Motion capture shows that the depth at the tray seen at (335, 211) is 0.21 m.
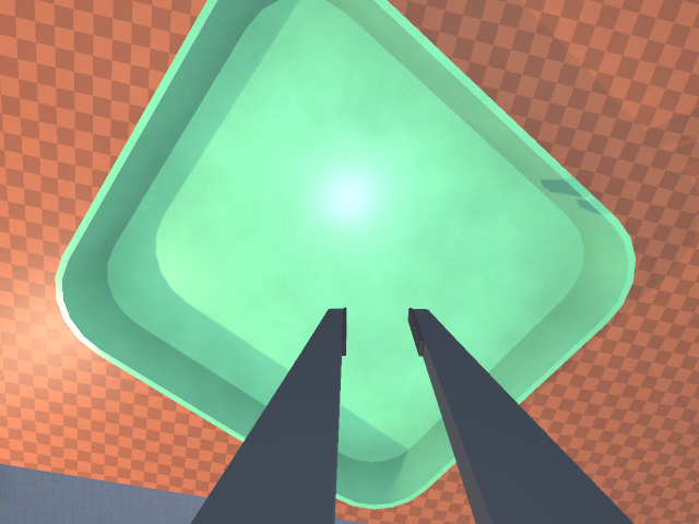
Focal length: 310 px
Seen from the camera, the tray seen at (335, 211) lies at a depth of 0.21 m.
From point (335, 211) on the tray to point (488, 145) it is 0.107 m.
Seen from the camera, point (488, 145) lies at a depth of 0.199 m.
